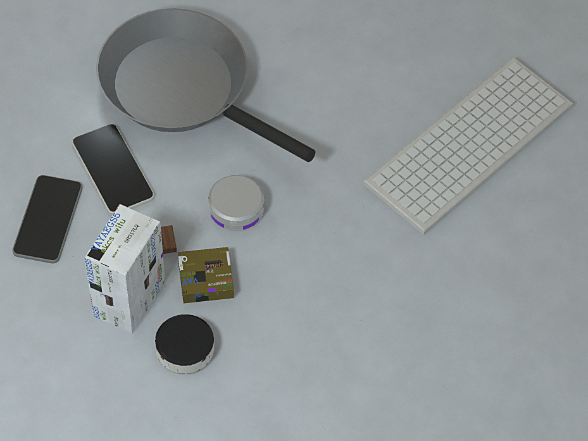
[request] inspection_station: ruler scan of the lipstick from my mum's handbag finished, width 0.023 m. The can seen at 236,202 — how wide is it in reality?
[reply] 0.08 m
